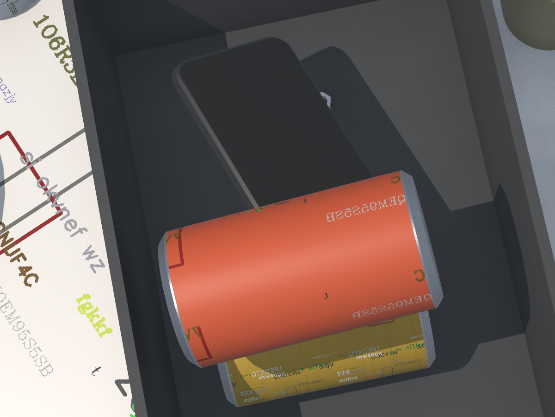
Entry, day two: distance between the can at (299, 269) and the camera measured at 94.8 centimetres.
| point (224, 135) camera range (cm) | 104.7 |
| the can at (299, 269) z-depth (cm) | 94.8 |
